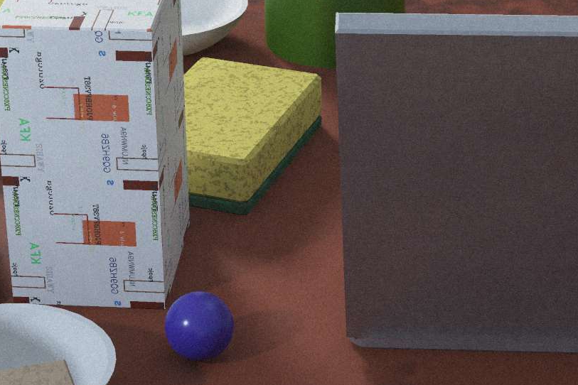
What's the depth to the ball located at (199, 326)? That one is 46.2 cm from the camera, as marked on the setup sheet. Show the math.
Depth ≈ 46.2 cm (as stated)
No estimate is needed, so the answer is 46.2 cm.
